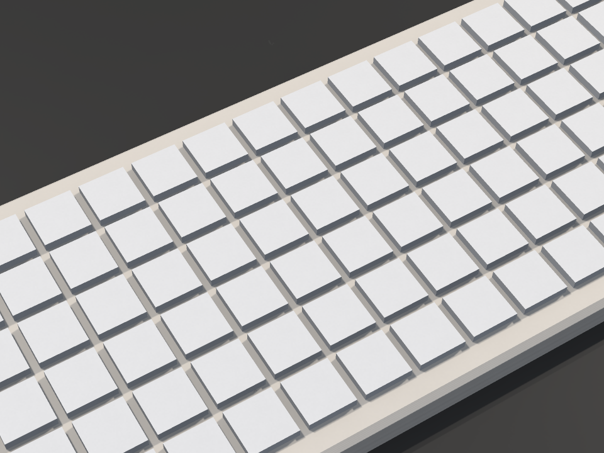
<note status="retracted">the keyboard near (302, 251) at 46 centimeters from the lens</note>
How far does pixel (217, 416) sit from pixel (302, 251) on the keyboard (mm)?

61 mm.

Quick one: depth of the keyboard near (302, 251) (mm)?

381 mm.

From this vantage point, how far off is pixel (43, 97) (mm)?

441 mm.

